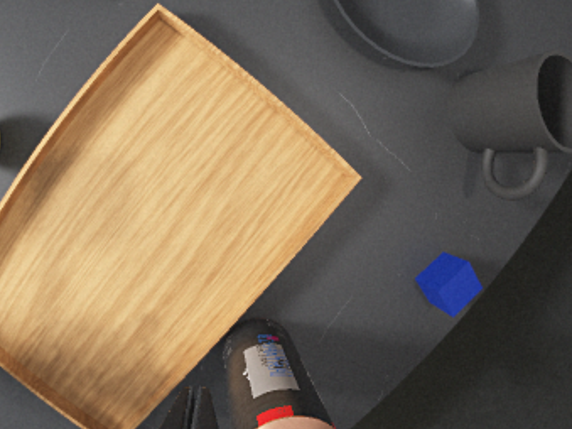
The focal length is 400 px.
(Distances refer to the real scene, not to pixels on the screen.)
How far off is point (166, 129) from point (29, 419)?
0.274 m

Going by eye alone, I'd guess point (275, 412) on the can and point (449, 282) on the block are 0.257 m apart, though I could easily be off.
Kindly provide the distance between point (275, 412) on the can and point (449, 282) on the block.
0.172 m

